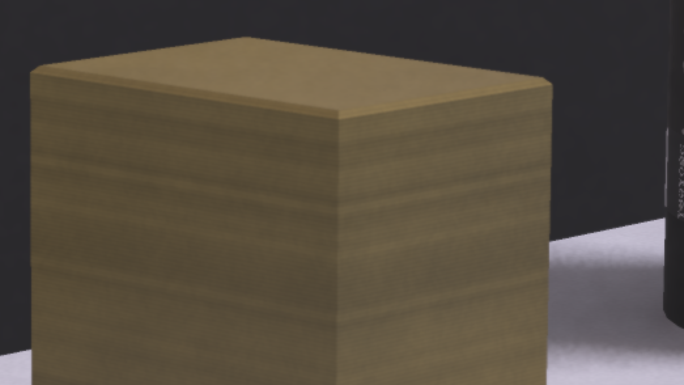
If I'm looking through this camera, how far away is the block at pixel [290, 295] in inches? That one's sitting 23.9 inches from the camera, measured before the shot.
23.9 inches
